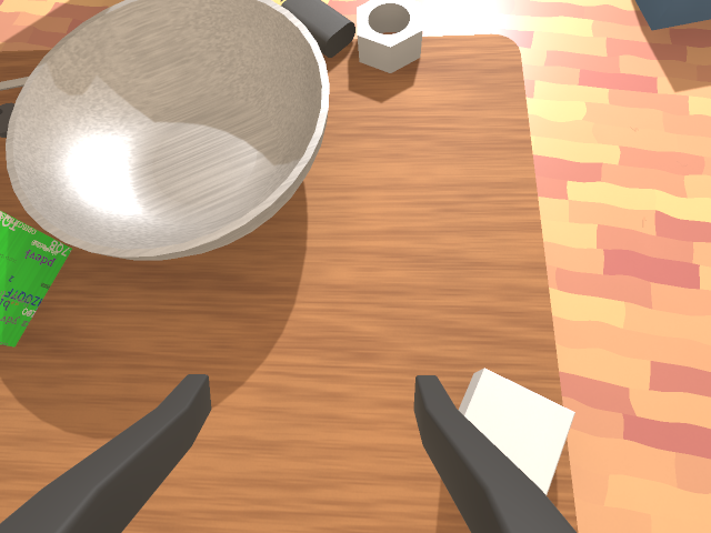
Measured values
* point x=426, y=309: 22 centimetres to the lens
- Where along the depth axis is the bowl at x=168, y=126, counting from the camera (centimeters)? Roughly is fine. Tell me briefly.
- The depth is 27 centimetres.
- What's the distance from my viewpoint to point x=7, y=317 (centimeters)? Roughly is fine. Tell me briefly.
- 22 centimetres.
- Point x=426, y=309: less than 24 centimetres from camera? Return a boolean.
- True
